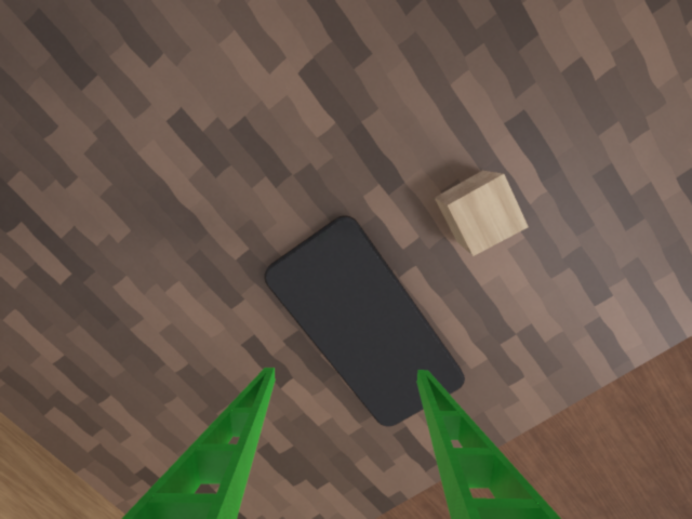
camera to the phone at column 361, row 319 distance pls Roughly 0.239 m
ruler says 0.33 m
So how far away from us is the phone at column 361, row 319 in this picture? 0.33 m
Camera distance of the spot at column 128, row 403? Roughly 0.371 m
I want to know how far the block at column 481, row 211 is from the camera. Roughly 0.27 m
